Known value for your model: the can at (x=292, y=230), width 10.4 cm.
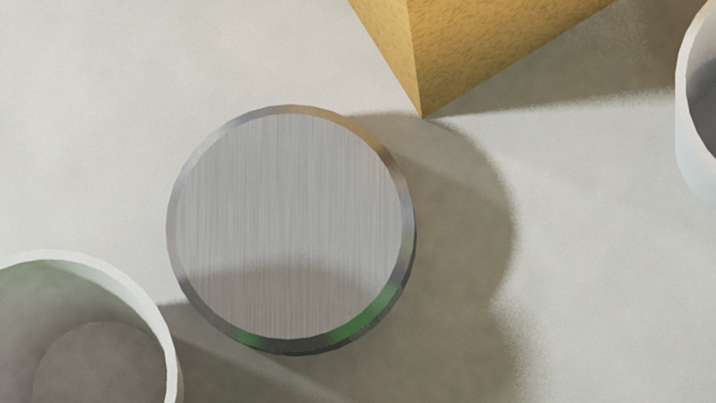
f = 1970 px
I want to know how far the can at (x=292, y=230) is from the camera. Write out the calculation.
True size = 10.4 cm (given)
Edges: (203, 140), (381, 319)
Apparent size = √((381 - 203)² + (319 - 140)²) = 252 px
Distance = focal length × true size / apparent size = 1970 × 10.4 / 252 = 81.3 cm
